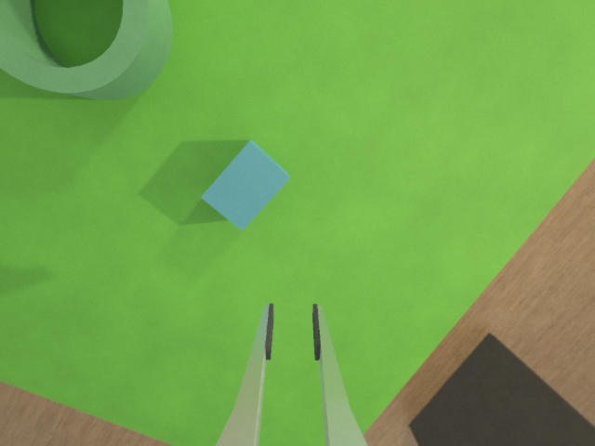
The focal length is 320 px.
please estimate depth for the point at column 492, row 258 301 mm or so.
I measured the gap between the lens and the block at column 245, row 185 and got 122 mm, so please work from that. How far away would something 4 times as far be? That would be 488 mm.
